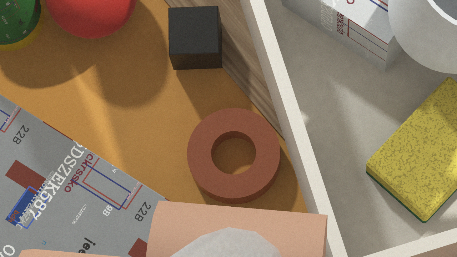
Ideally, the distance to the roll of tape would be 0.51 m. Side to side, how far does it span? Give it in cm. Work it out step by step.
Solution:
Depth ~ 104.5 cm
Edge pixels: (188, 165), (279, 146)
Apparent size = sqrt((279 - 188)**2 + (165 - 146)**2) = 93 px
Focal length ~ 1470 px
Real size = depth * apparent size / focal length = 104.5 * 93 / 1470 = 6.6 cm
